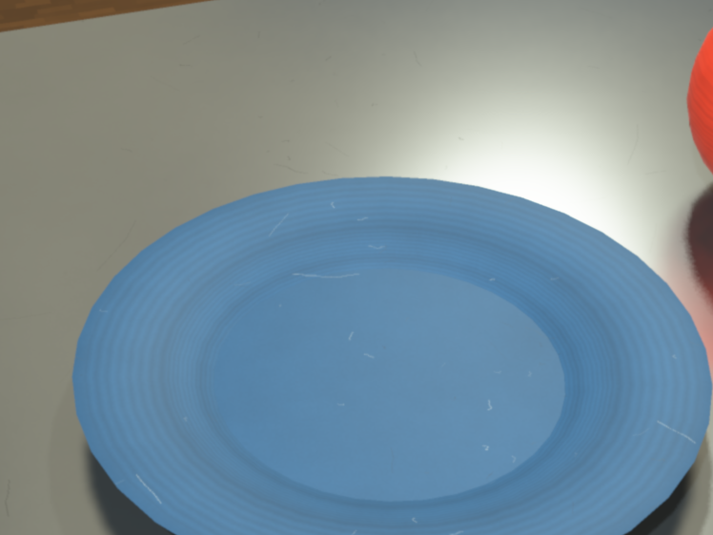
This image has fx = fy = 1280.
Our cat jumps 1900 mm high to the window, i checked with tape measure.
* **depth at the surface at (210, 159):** 468 mm
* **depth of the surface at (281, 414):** 353 mm
